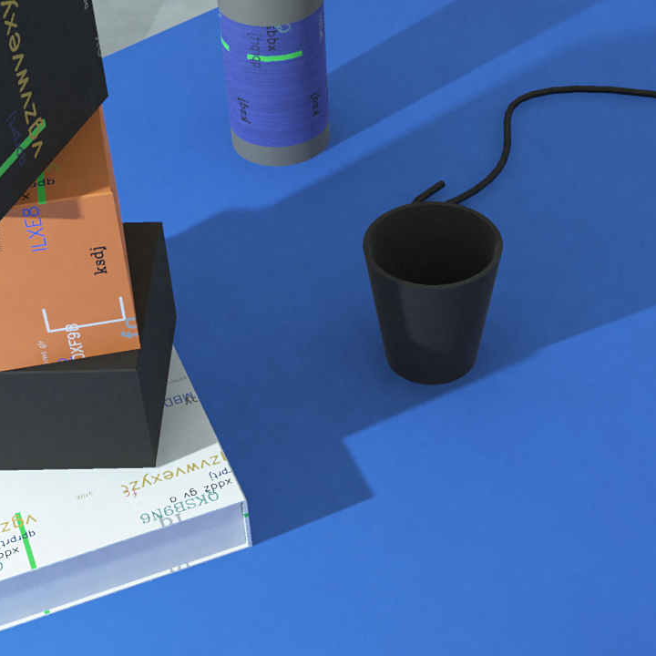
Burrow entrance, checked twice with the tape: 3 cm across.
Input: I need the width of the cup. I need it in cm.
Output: 6.4 cm
